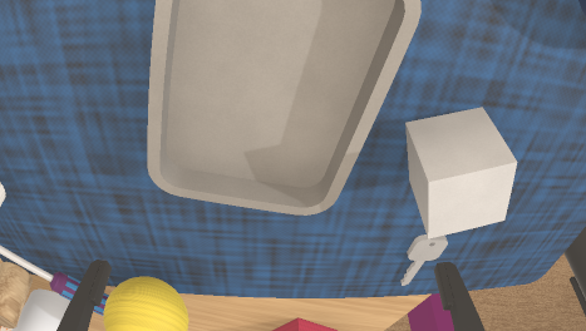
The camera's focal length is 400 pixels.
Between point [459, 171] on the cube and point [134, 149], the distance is 14.1 cm.
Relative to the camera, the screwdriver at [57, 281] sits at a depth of 23.7 cm.
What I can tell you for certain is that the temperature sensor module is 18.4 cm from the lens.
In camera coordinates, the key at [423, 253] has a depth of 23.1 cm.
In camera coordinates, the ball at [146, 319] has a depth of 20.8 cm.
